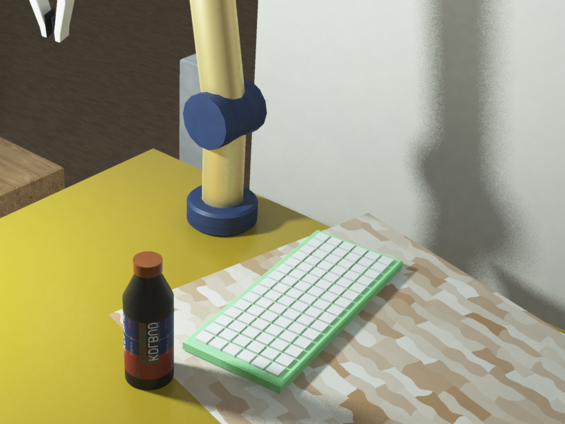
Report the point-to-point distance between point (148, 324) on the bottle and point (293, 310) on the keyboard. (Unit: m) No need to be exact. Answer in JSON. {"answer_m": 0.21}
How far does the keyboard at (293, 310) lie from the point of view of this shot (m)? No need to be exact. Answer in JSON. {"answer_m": 1.14}
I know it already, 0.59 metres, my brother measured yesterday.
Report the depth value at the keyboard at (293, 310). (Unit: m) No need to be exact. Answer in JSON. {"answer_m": 0.59}
